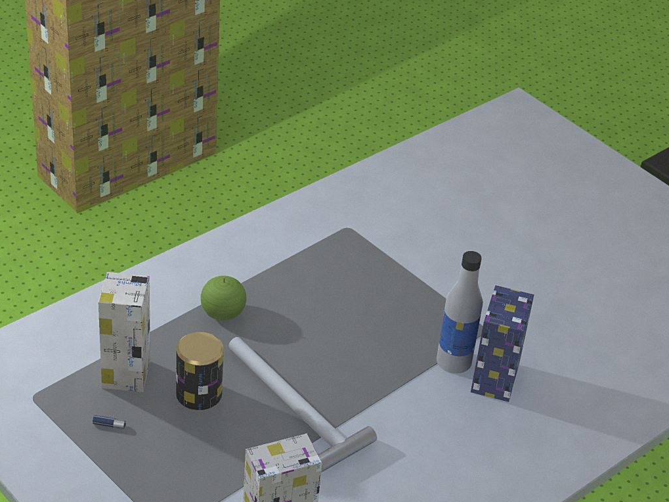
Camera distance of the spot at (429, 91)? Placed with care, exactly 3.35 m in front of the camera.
3.35 m

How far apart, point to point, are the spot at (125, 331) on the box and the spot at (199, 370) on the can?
0.1 m

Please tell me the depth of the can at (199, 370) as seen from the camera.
1.72 m

